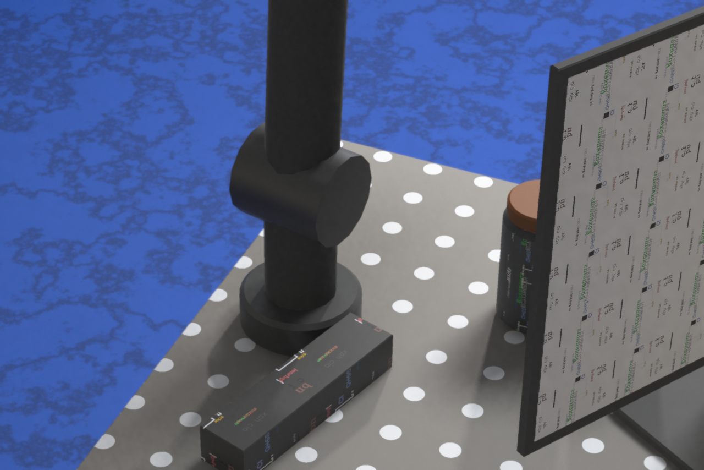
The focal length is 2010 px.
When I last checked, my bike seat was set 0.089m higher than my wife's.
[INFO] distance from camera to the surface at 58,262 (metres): 2.89
